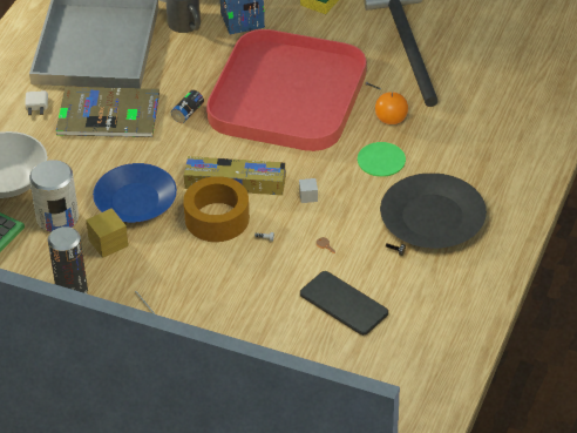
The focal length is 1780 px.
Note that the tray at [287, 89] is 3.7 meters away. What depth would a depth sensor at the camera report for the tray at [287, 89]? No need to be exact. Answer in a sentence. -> The depth is 3.7 meters.
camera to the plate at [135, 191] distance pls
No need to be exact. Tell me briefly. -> 3.5 meters from the camera.
